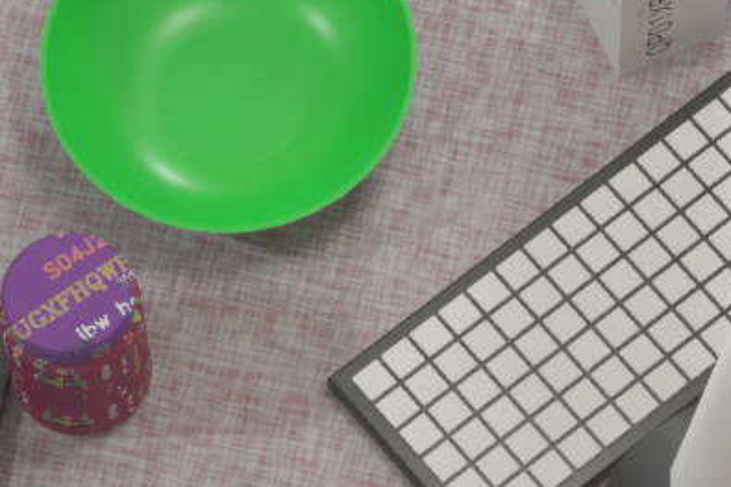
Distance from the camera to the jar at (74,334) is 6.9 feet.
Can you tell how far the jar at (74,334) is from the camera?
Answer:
6.9 feet
